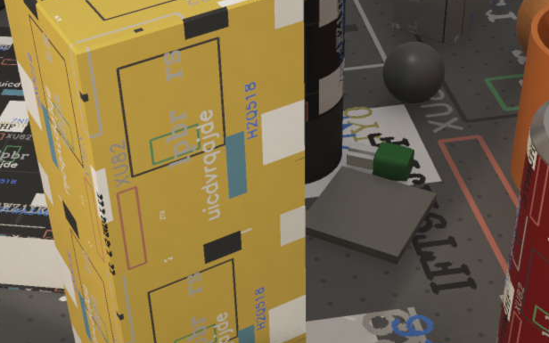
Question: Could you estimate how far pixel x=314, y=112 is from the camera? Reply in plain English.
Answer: 19.6 inches from the camera.

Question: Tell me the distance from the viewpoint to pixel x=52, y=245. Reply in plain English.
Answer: It's about 17.7 inches away.

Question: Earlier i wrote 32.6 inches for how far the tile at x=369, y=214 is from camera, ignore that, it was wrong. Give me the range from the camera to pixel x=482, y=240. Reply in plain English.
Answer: Roughly 19.2 inches from the viewpoint.

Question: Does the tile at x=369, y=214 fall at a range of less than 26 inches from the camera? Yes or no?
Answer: Yes

